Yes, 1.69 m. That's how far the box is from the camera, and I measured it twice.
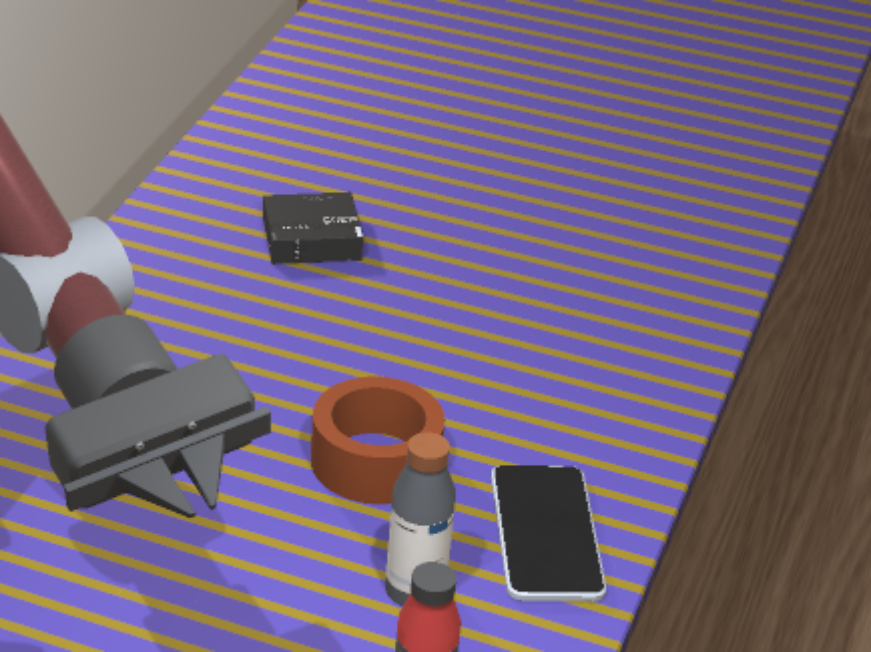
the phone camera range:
1.42 m.
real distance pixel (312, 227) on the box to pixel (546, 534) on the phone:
0.4 m.
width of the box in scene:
0.08 m.
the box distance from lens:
1.69 m.
